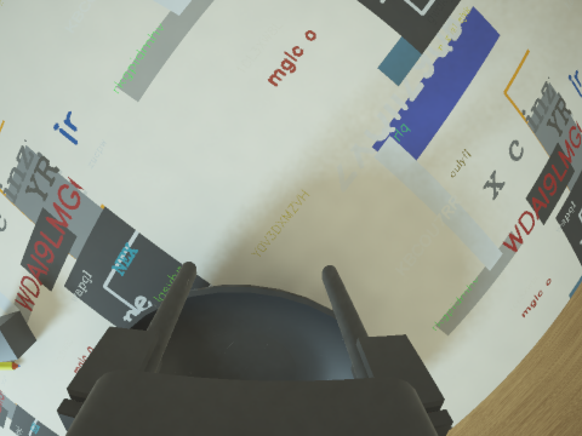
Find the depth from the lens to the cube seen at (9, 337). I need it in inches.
7.2 in
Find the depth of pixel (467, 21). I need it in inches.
7 in
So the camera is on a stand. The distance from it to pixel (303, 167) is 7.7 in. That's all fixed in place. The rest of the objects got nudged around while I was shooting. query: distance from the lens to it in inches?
7.7 in
